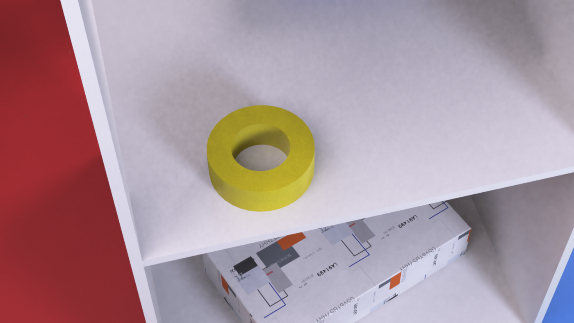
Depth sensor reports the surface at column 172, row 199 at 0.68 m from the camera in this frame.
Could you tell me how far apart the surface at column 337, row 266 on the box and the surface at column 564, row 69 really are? about 0.282 m
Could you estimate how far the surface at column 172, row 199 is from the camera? 0.68 m
